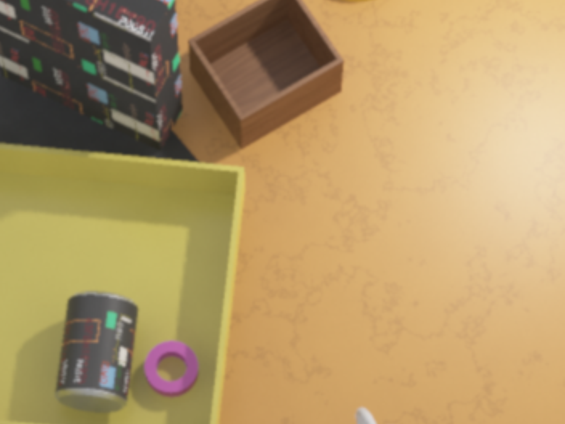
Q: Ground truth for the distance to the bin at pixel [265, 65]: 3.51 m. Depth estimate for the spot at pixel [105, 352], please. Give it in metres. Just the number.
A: 3.29
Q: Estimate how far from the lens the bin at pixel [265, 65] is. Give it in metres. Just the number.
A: 3.51
